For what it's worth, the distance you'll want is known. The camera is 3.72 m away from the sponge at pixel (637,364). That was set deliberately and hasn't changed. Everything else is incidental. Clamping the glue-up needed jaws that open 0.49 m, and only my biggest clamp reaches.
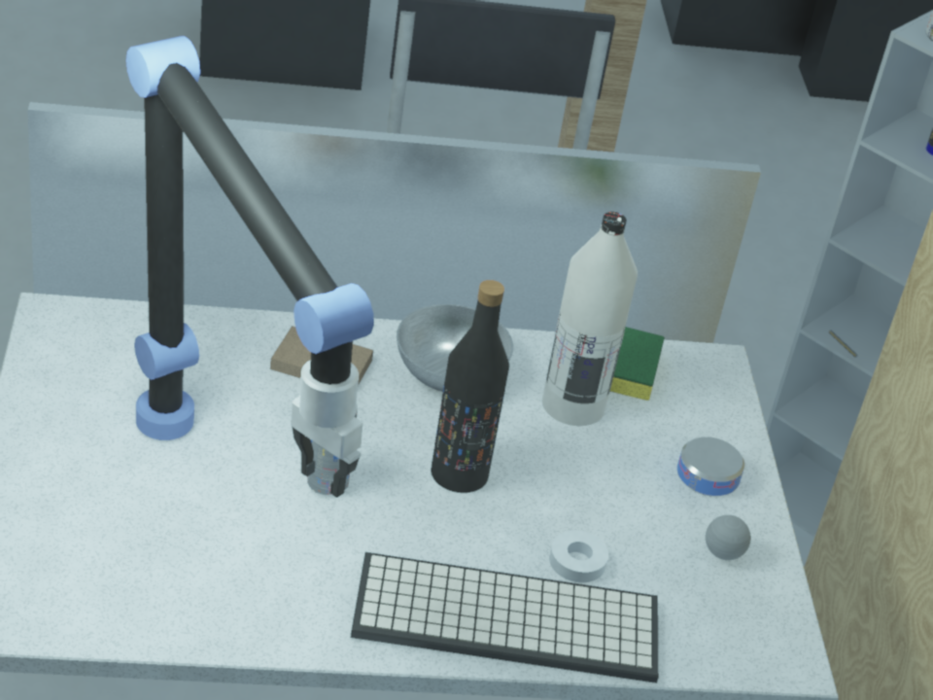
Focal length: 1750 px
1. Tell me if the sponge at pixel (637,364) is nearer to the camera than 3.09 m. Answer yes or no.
No.
